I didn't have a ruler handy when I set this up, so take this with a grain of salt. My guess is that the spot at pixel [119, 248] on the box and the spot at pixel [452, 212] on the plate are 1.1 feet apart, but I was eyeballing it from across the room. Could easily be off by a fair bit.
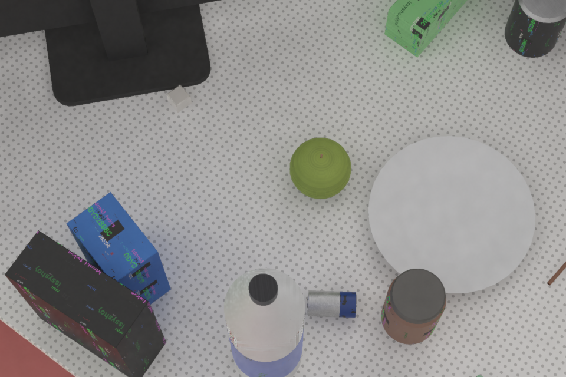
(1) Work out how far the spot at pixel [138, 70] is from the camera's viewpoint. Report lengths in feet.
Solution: 5.2 feet.
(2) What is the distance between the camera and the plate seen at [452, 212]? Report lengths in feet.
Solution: 5 feet.
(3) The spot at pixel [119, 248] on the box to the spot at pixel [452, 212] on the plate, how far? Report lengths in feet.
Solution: 1.5 feet.
